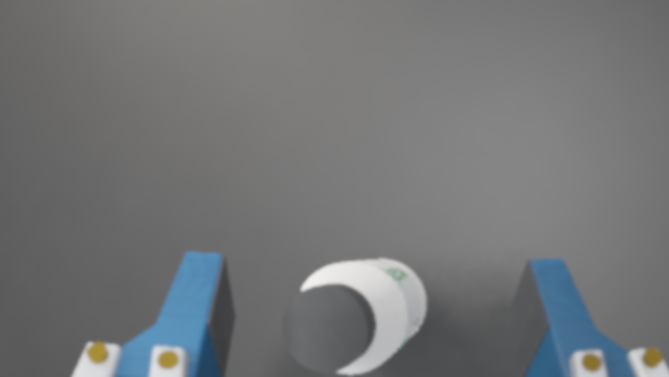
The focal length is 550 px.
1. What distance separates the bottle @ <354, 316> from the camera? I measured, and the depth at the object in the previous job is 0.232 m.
Roughly 0.177 m.
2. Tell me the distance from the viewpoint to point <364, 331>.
Its depth is about 0.175 m.
